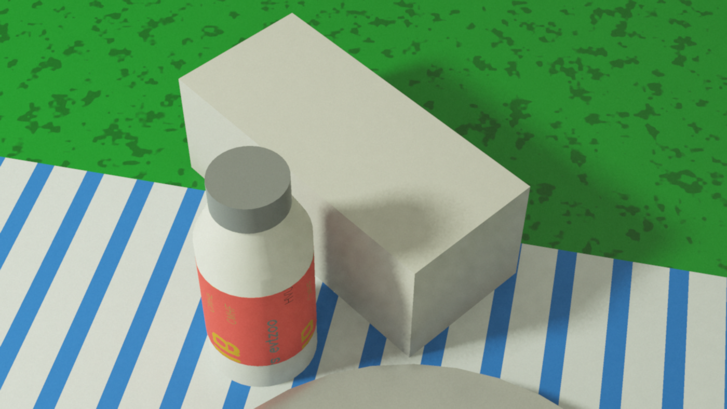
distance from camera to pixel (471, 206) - 47.1 centimeters.
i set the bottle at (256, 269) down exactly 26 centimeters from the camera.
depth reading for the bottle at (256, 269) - 26 centimeters.
